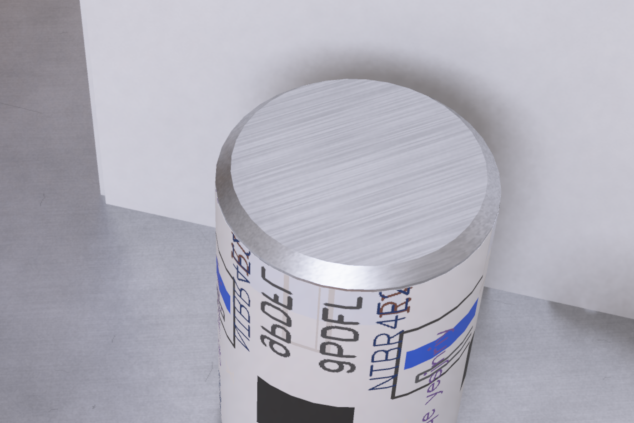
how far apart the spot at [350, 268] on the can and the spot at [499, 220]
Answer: 4.9 in
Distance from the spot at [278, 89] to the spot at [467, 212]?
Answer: 4.1 in
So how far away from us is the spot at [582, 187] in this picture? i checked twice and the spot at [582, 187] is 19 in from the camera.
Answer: 19 in
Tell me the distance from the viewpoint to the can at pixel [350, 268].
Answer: 15 in
